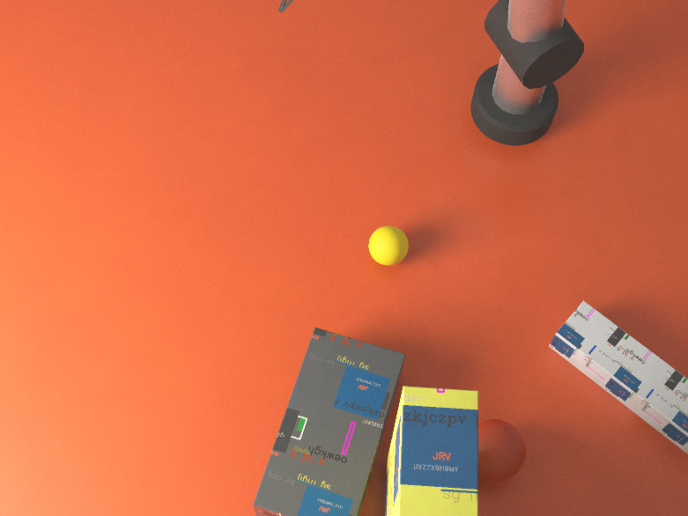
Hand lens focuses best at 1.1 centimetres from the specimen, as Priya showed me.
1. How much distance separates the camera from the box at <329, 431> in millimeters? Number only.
913
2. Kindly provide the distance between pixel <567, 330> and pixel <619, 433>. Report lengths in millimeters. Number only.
108
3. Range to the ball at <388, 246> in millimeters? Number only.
1018
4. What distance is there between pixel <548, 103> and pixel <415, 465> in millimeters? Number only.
499
